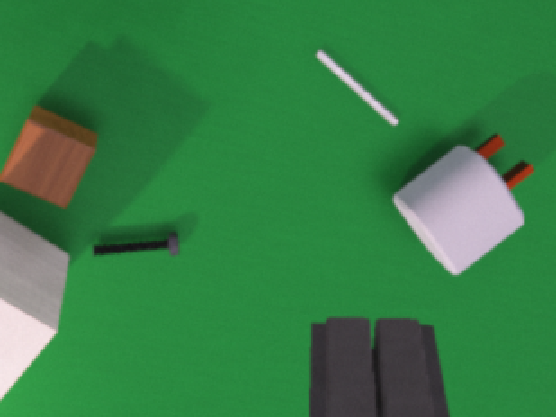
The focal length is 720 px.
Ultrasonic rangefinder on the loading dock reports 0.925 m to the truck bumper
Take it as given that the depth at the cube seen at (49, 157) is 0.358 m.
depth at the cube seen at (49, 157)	0.358 m
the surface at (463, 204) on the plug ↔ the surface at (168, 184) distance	0.167 m
